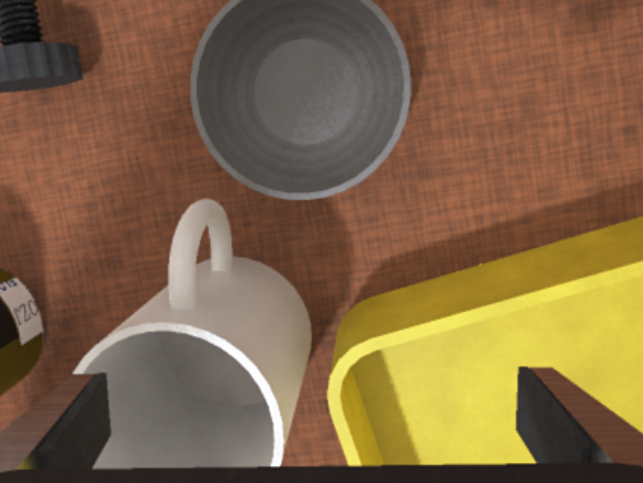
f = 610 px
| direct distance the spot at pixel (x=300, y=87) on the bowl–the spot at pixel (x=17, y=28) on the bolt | 13.2 centimetres |
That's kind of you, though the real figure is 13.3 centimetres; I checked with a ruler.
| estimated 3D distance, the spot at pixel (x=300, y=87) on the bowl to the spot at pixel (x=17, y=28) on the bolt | 13.3 centimetres |
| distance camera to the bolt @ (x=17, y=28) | 26.9 centimetres |
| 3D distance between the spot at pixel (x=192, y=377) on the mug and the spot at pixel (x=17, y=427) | 23.3 centimetres |
